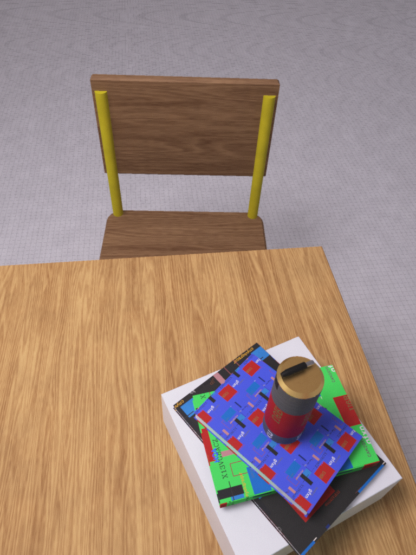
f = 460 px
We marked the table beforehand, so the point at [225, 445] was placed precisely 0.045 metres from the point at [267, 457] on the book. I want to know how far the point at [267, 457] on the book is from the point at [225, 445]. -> 0.045 metres.
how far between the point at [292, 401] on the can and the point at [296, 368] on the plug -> 0.028 metres.
